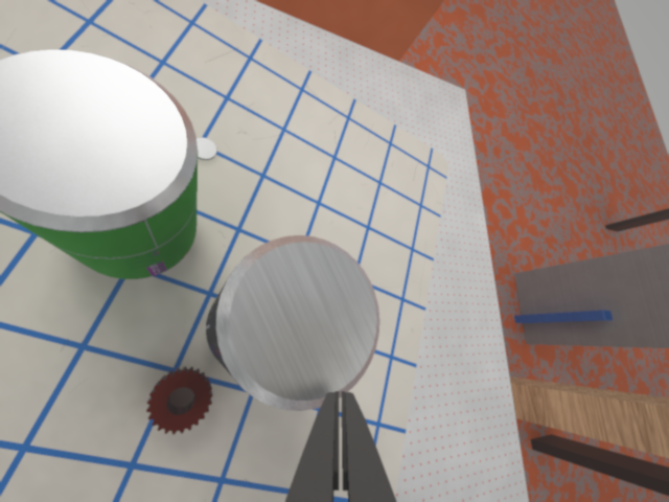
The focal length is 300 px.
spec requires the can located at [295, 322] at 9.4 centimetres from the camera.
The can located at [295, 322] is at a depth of 10.9 centimetres.
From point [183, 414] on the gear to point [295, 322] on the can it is 11.8 centimetres.
